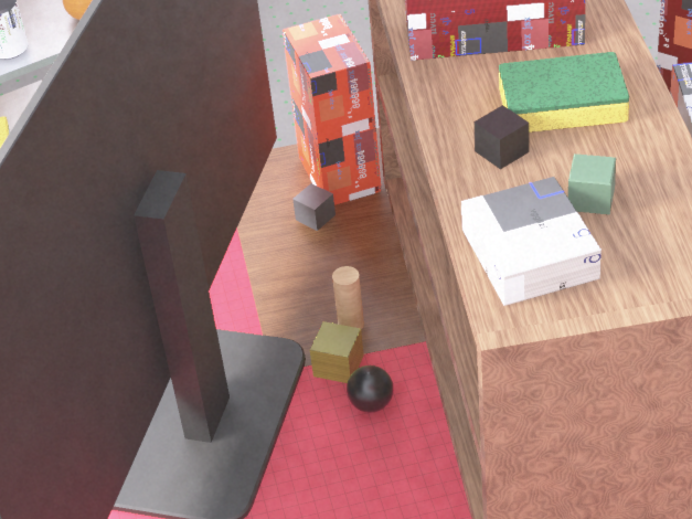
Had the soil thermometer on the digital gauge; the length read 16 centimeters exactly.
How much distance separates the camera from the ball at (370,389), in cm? 145.2 centimeters
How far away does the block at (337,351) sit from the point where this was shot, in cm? 148.8 centimeters
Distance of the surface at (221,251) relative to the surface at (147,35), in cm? 29.5 centimeters
